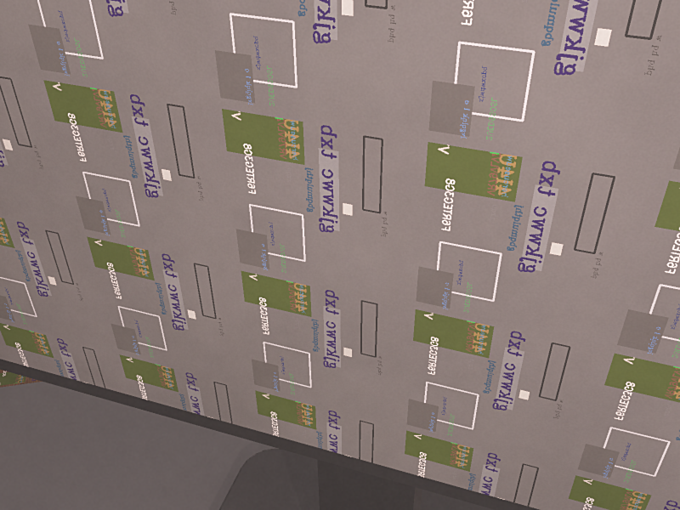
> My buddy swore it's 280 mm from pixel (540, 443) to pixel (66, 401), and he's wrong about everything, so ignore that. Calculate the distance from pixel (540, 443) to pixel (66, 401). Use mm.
415 mm
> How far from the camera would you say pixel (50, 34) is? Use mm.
280 mm
